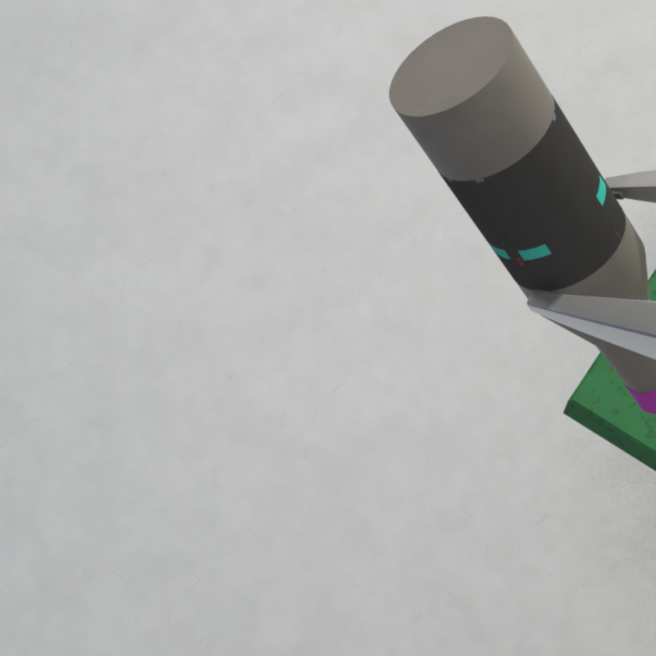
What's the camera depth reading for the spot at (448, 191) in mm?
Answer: 2049 millimeters
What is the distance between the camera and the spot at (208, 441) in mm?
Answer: 1930 millimeters
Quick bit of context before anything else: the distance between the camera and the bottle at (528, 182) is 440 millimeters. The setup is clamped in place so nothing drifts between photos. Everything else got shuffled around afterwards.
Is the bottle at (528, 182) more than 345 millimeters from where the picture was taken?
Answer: yep
